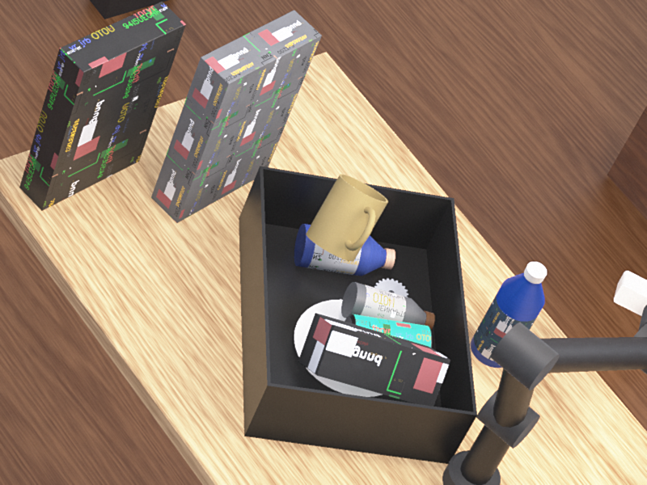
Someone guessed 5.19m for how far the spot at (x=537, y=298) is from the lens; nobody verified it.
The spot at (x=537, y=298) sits 3.25m from the camera.
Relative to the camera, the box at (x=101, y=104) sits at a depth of 3.18m.
